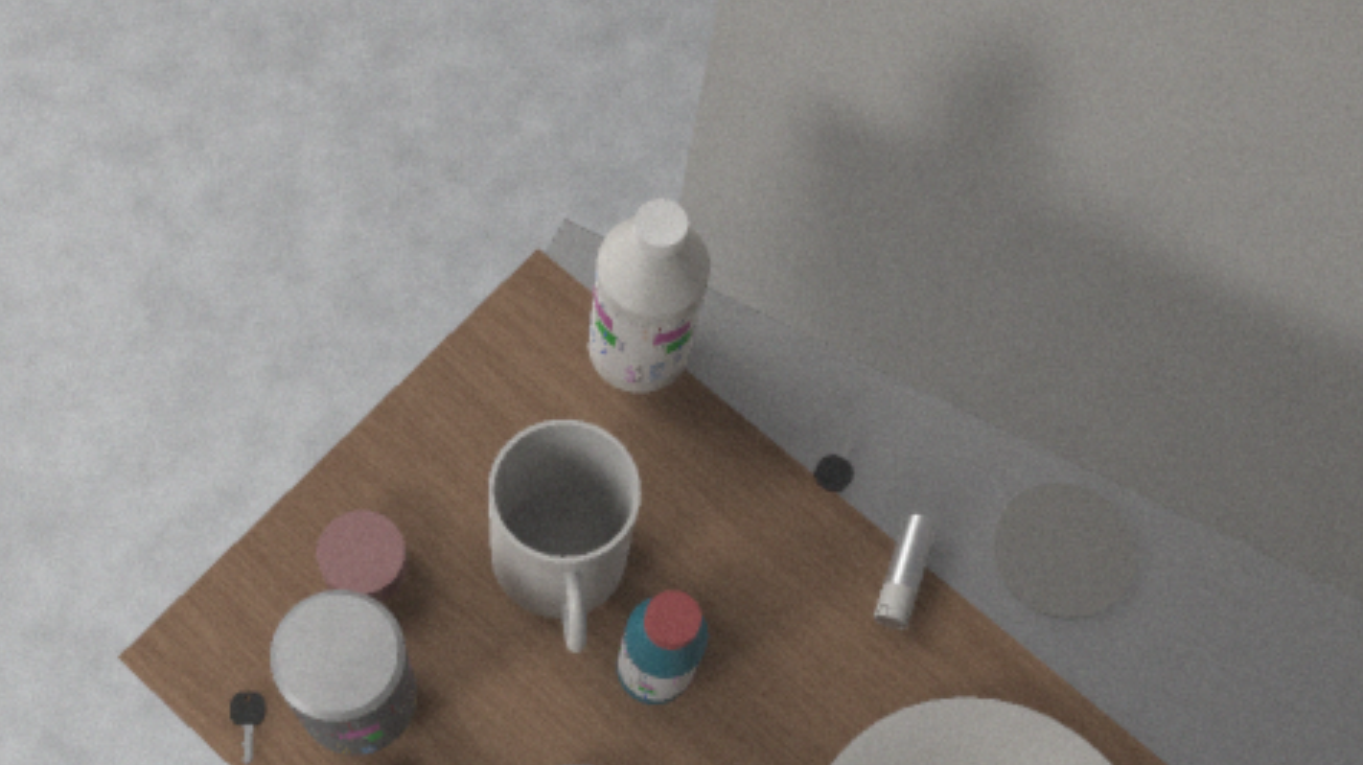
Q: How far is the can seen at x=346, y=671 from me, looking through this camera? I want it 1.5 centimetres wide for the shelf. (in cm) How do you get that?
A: Real size ≈ 7.0 cm
Opposite edges: (288, 701), (404, 644)
Size in the image = √((404 − 288)² + (701 − 644)²) = 129 px
Focal length ≈ 1500 px
Depth = focal length × real size / size in the image = 1500 × 7.0 / 129 = 81.4 cm
